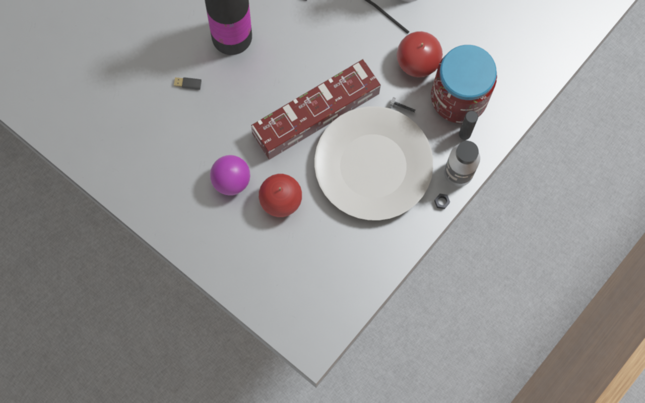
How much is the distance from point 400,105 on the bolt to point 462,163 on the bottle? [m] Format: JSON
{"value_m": 0.16}

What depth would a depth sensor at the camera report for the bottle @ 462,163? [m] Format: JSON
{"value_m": 1.73}

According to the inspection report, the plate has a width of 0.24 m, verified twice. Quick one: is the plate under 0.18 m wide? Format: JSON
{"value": false}

